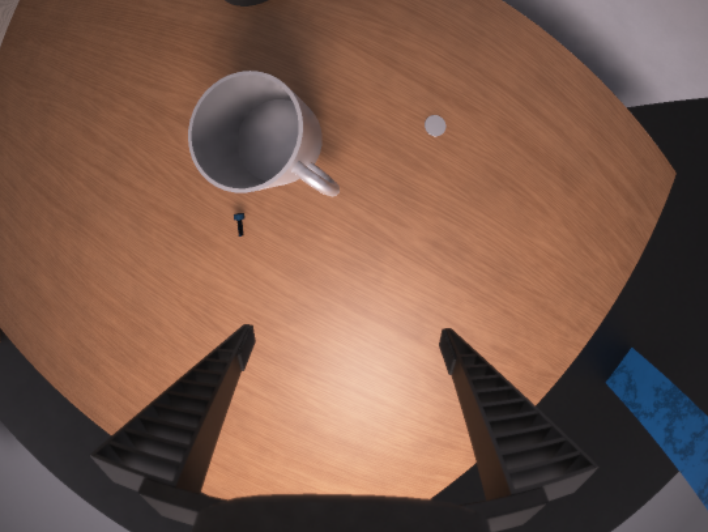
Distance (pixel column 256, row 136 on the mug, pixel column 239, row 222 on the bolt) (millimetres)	88
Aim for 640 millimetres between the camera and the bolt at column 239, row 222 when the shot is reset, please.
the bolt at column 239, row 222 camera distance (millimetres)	305
